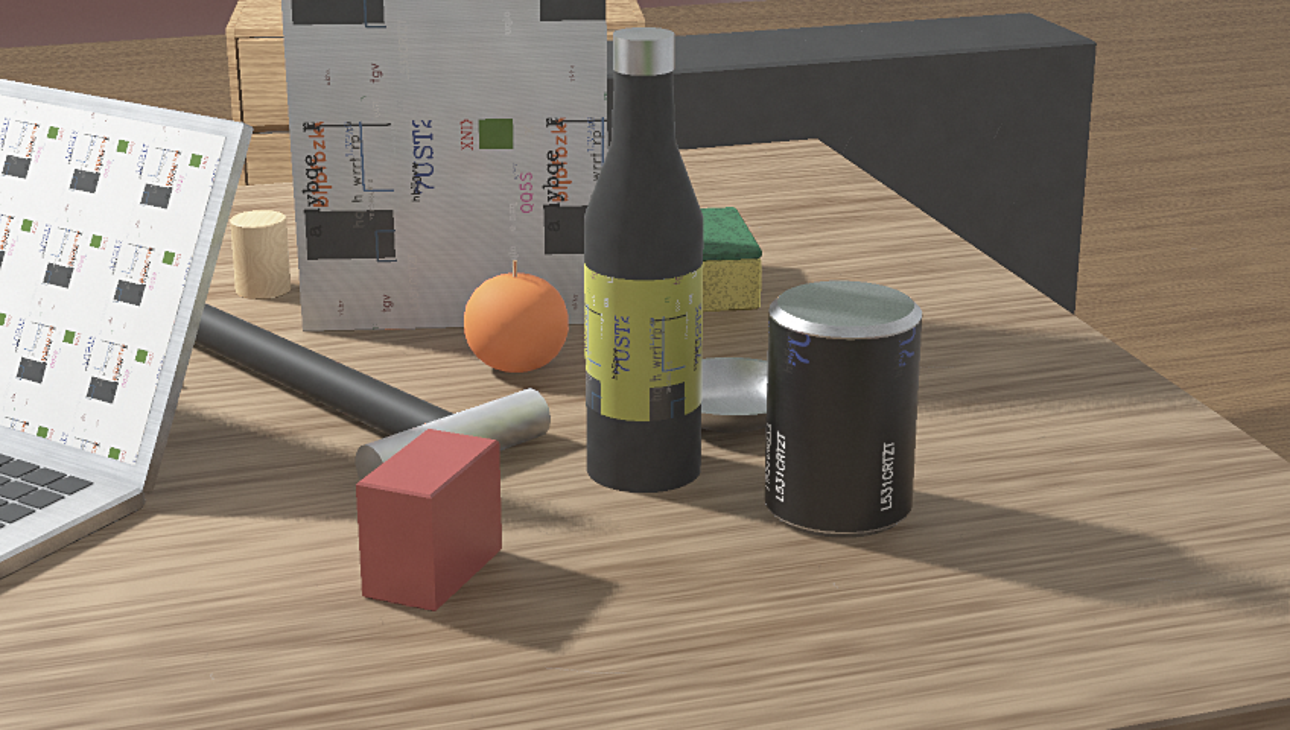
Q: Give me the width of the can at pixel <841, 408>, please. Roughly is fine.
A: 7 cm.
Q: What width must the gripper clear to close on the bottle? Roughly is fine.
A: 6 cm.
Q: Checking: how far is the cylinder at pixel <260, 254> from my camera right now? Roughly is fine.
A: 132 cm.
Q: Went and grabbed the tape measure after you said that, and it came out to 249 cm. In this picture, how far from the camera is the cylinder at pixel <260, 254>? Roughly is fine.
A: 249 cm.
